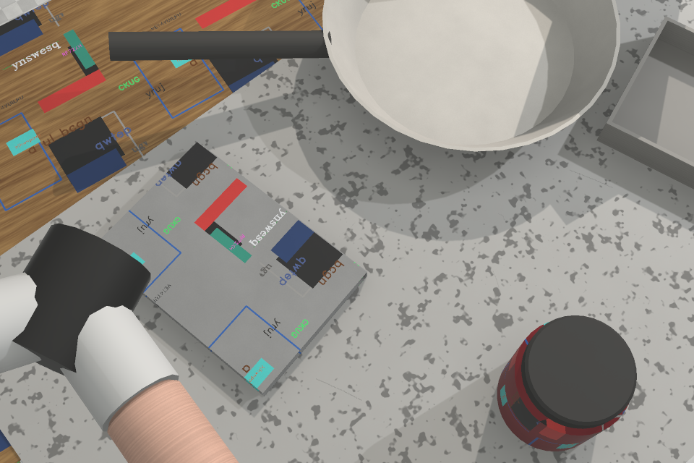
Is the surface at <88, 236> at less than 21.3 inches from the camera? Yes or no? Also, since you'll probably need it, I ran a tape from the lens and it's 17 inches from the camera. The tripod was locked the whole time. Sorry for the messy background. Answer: Yes.
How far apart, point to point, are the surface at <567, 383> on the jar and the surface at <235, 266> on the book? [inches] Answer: The vector from the surface at <567, 383> on the jar to the surface at <235, 266> on the book has a length of 9.2 inches.
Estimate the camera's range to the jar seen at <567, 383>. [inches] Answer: Seen from the camera, the jar seen at <567, 383> lies at a depth of 19.4 inches.
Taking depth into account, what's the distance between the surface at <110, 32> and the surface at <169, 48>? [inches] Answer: The segment joining the surface at <110, 32> and the surface at <169, 48> has a length of 1.6 inches.
